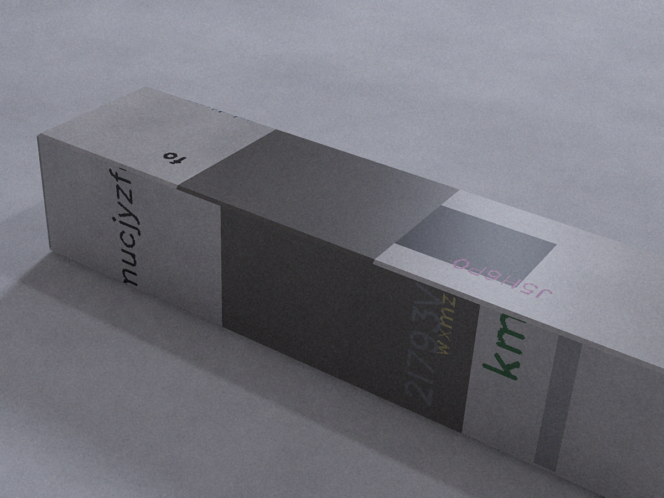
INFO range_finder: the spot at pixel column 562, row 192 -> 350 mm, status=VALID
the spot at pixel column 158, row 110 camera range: 301 mm
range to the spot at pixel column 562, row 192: 350 mm
